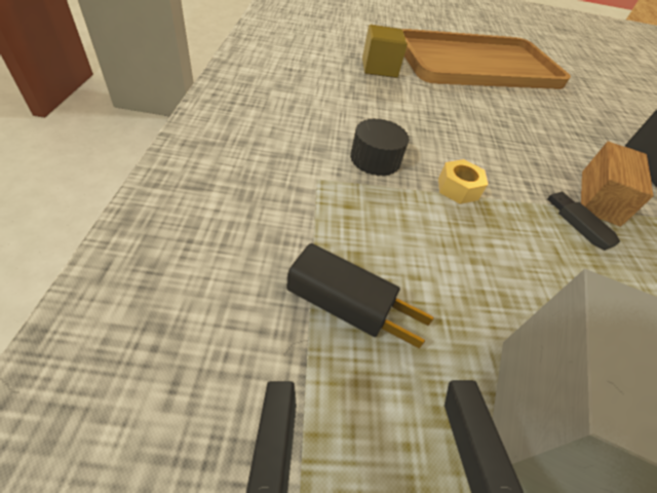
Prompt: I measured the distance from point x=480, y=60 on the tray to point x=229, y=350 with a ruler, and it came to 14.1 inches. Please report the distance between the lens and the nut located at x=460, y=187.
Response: Depth: 8.2 inches.

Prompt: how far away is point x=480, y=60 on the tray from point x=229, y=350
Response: I'll go with the given 14.1 inches.

